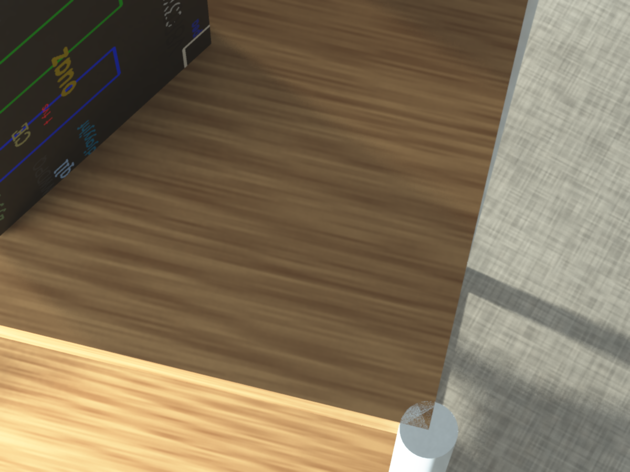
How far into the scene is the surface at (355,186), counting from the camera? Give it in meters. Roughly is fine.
0.54 meters.
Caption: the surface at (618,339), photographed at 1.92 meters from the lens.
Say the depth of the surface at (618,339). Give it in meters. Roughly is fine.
1.92 meters.
